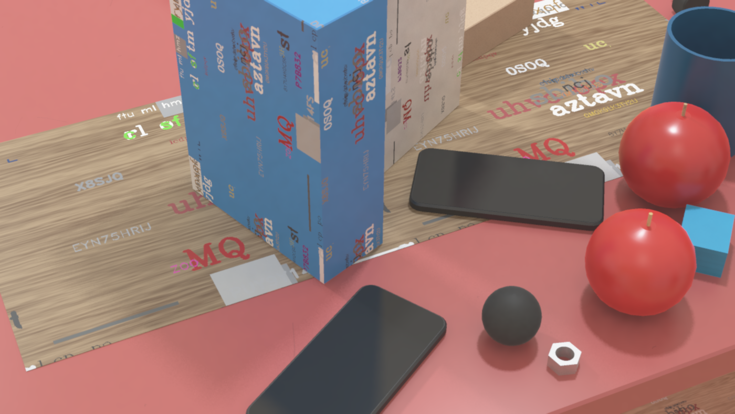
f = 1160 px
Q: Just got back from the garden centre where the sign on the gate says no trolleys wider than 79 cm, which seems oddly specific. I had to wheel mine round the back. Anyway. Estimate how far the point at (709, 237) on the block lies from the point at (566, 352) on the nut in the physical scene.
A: 14.4 cm.
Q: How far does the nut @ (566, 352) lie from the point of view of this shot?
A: 77.1 cm.
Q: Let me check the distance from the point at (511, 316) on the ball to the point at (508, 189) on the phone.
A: 15.9 cm.
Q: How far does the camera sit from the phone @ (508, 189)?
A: 88.9 cm.
